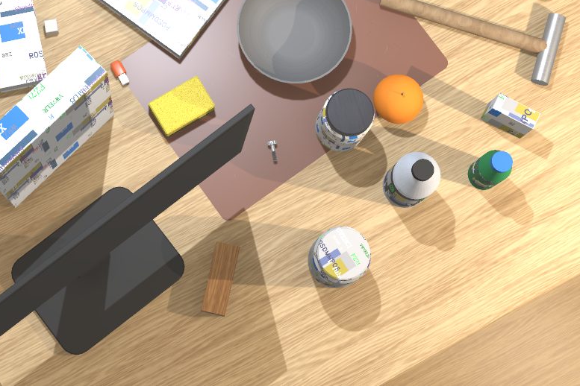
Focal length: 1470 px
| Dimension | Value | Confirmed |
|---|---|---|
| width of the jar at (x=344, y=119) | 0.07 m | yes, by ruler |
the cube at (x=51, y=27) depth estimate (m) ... 2.22
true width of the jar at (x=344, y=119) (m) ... 0.07
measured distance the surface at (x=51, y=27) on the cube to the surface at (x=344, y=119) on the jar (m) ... 0.47
